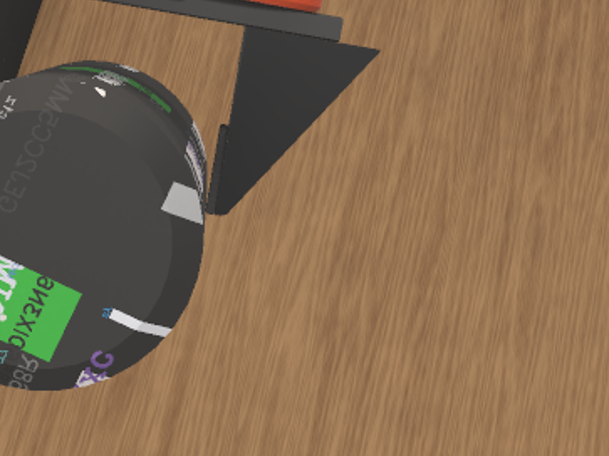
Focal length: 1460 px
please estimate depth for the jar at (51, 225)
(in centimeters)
~28.4 centimeters
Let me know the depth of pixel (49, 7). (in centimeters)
~159 centimeters
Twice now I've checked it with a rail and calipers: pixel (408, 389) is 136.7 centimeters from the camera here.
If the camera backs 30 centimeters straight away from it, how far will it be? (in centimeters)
166.7 centimeters
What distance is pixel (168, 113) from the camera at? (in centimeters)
~33.5 centimeters
